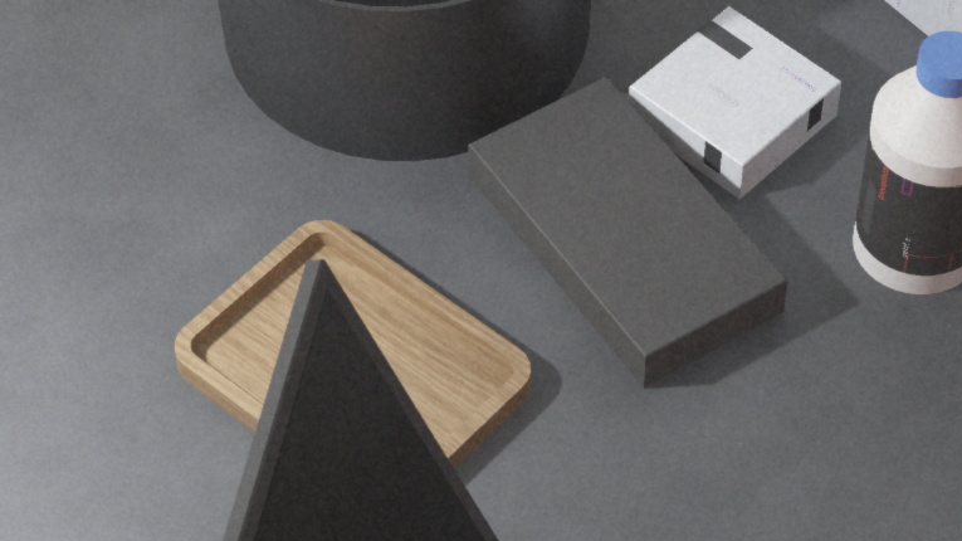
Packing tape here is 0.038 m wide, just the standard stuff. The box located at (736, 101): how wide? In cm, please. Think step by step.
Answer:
Distance from the camera ≈ 139.2 cm
Opposite edges: (674, 151), (793, 49)
Apparent size = sqrt((793 - 674)^2 + (151 - 49)^2) = 157 px
Focal length ≈ 2730 px
True size = distance from the camera * apparent size / focal length = 139.2 * 157 / 2730 = 8.0 cm
